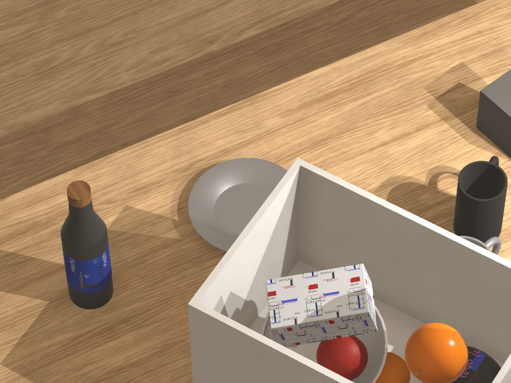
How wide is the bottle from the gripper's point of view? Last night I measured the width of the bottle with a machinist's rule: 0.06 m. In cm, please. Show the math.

Real size = 6.0 cm (given)
There's nothing to calculate: the width is 6.0 cm.
